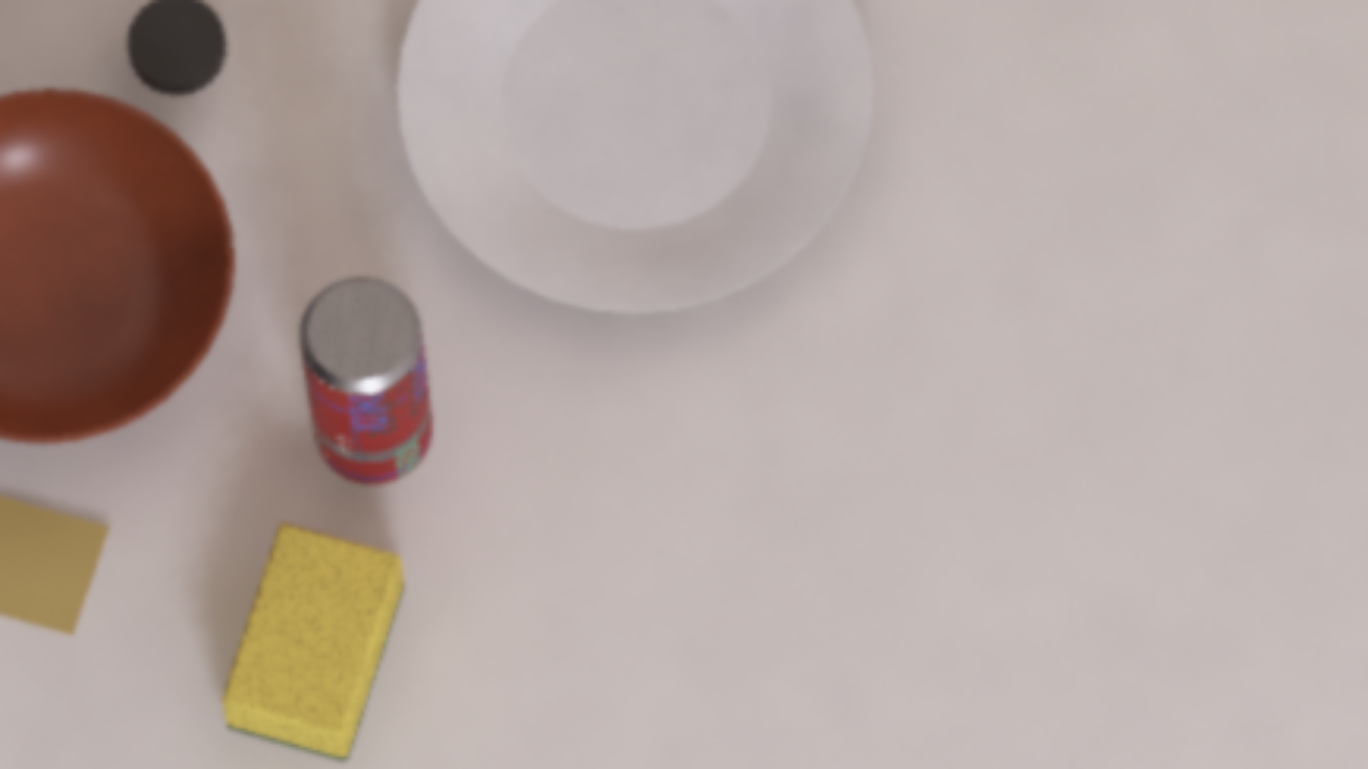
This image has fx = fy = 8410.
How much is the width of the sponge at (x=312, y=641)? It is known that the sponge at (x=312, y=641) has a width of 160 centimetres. That 160 centimetres doesn't fit this picture. I'd estimate 6 centimetres.
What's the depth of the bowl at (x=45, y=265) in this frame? 375 centimetres
